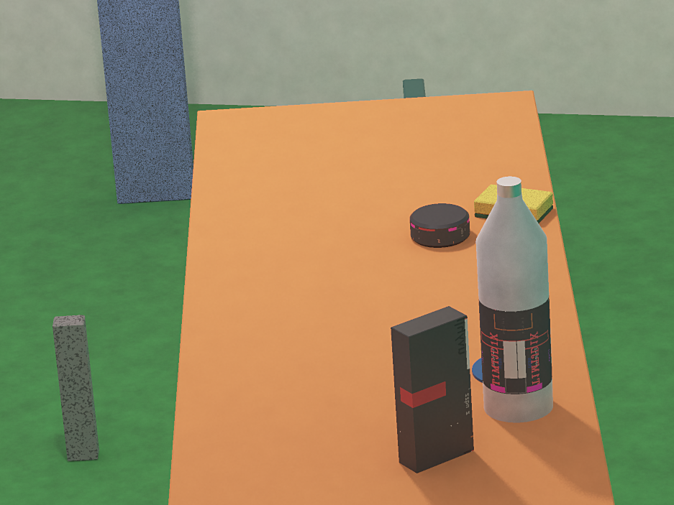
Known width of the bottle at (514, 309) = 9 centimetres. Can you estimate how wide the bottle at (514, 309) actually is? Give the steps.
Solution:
Real span = 9.0 cm (your figure)
So the width is 9.0 cm.
